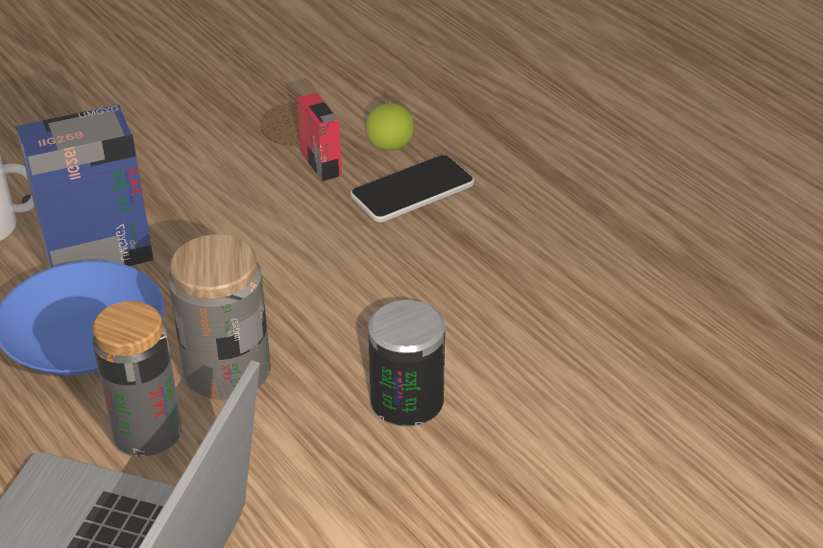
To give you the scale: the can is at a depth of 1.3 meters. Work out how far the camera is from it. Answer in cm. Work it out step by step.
Depth = 130.0 cm (your figure)
Answer: 130.0 cm
